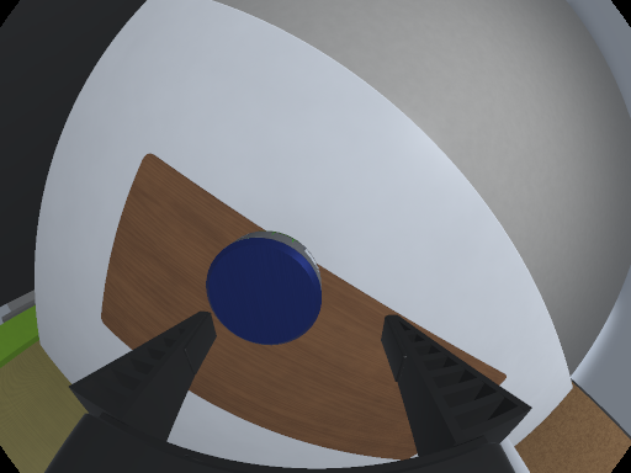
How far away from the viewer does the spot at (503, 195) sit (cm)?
106.1
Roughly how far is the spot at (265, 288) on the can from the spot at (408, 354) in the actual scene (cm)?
10.2
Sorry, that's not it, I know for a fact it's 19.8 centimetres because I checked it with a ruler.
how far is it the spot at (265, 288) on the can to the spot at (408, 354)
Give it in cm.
19.8
